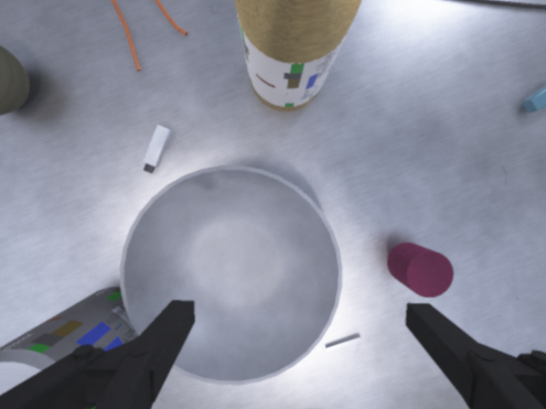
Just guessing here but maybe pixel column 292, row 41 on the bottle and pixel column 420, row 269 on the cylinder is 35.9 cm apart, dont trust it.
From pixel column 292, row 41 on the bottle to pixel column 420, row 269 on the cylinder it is 18.4 cm.
